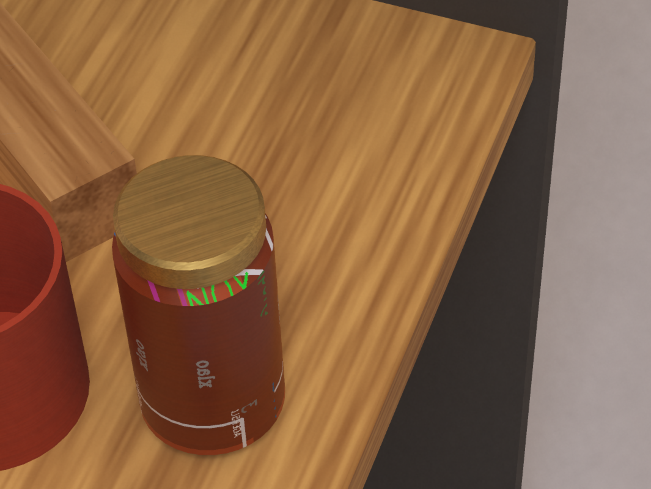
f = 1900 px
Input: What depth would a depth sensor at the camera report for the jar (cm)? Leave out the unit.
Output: 70
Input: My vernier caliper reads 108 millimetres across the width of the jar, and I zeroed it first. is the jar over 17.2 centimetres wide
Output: no
